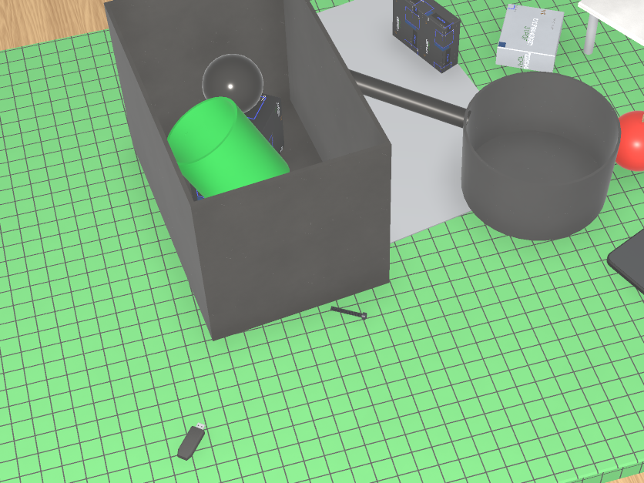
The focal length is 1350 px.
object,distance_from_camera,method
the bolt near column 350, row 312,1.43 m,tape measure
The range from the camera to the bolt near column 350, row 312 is 1.43 m.
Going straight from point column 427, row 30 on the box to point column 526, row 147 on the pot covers 0.19 m.
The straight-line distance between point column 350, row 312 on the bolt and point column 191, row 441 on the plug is 0.22 m.
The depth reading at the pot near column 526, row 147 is 1.57 m.
